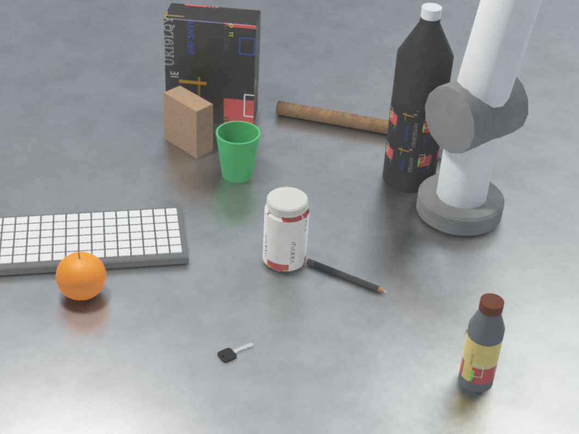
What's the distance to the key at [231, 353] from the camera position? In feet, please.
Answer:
4.6
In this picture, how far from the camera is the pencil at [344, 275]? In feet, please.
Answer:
5
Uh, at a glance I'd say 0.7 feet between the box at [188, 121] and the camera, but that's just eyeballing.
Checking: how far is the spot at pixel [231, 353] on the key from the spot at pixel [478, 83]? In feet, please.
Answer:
1.7
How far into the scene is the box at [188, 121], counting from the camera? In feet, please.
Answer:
5.7
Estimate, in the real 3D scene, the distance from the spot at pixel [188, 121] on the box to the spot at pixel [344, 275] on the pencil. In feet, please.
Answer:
1.4
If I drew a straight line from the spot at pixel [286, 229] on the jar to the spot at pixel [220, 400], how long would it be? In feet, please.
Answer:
0.9
